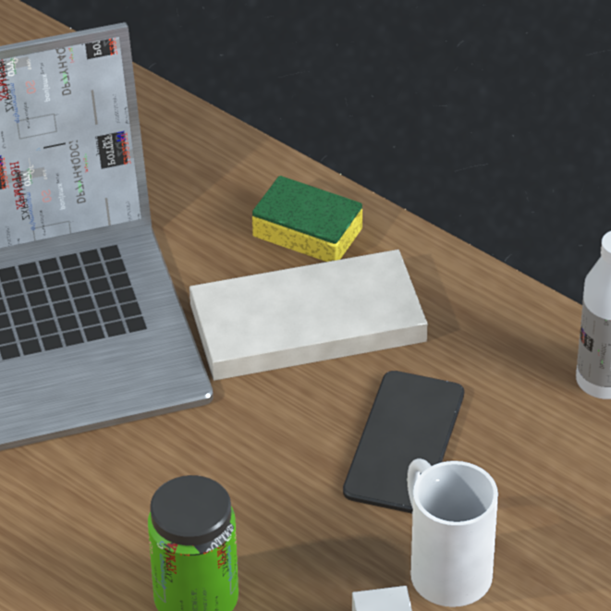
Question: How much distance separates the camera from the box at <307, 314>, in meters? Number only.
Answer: 2.38

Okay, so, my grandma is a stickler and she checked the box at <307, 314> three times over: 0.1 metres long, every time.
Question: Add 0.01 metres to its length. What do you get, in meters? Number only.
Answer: 0.11

